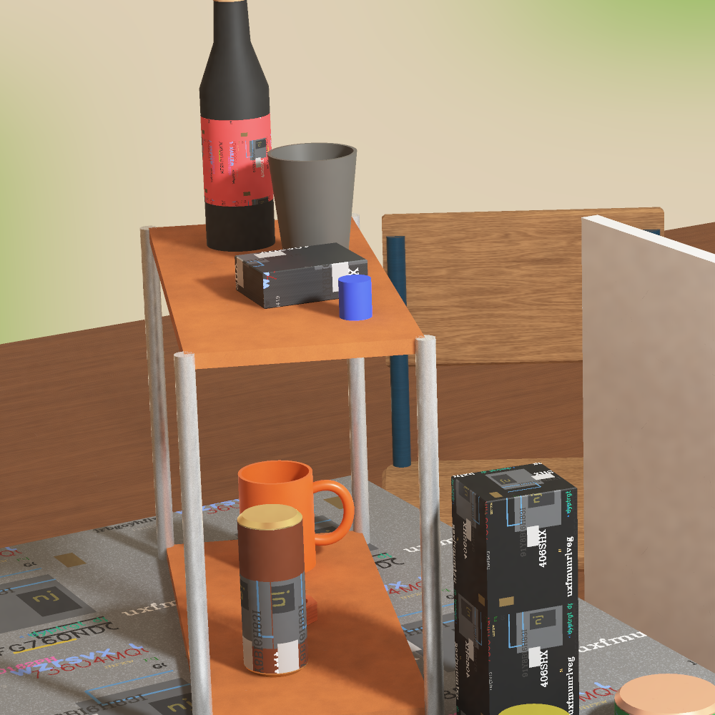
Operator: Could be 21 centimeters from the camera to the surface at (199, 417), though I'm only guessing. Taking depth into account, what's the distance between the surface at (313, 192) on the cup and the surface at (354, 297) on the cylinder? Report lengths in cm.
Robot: They're about 15 centimeters apart.
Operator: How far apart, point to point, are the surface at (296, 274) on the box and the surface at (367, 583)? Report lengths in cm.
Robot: Straight line: 37 centimeters.
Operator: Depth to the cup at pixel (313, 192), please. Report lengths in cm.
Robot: Somewhere near 221 centimeters.
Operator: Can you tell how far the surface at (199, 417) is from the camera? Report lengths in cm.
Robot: I'd estimate 591 centimeters.
